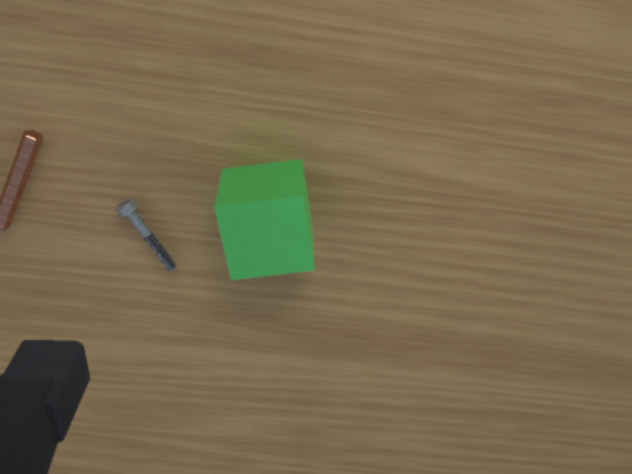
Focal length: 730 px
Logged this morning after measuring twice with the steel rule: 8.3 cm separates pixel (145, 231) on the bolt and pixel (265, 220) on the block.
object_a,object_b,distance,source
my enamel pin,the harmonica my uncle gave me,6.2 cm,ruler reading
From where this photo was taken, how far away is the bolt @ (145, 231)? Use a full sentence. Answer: The bolt @ (145, 231) has a depth from the camera of 41.5 cm.
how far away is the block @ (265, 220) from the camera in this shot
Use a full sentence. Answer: Measured from the camera, the block @ (265, 220) is 37.2 cm away.
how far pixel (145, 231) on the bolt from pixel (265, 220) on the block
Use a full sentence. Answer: The 3D distance between pixel (145, 231) on the bolt and pixel (265, 220) on the block comes to 8.3 cm.
